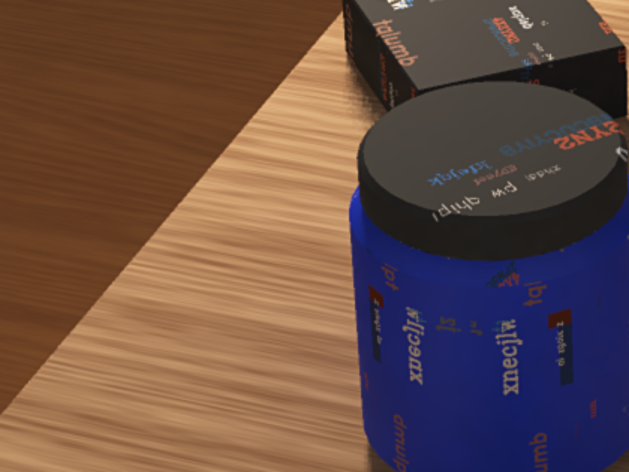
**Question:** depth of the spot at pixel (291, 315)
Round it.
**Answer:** 110 cm

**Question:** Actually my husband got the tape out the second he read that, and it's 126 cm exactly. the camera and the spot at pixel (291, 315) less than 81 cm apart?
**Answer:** no

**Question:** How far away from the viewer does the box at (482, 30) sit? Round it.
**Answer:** 136 cm

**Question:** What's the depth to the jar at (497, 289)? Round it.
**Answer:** 111 cm

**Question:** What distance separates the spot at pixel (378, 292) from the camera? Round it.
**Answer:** 113 cm

